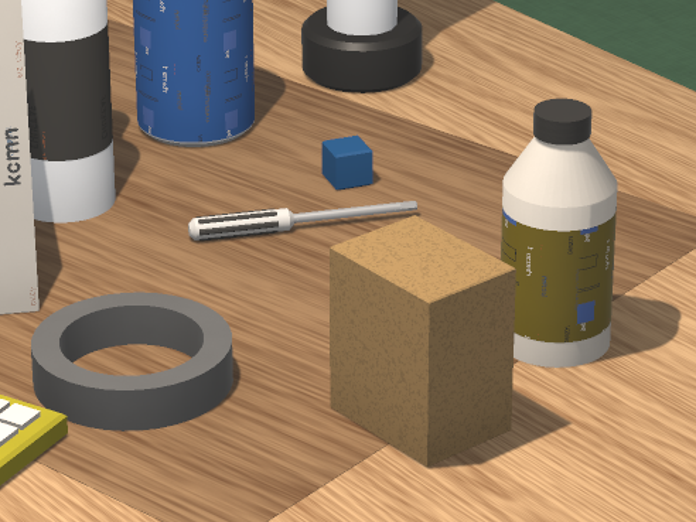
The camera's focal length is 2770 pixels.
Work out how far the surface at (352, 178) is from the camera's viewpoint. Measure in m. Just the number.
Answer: 1.66
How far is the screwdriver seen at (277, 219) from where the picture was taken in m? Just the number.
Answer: 1.6
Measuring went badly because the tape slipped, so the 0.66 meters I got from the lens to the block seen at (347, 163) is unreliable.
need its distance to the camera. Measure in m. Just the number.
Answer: 1.65
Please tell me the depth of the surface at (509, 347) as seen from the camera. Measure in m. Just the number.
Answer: 1.39
